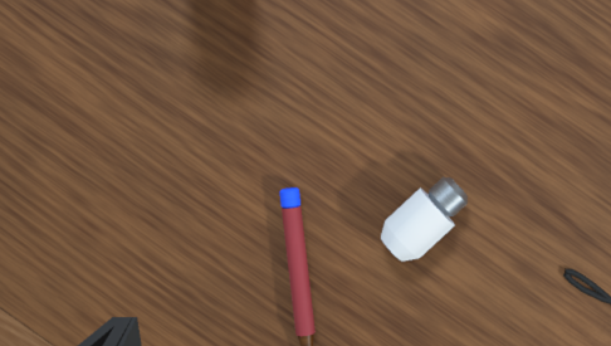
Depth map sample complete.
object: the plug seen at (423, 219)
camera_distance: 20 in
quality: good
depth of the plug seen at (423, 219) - 20 in.
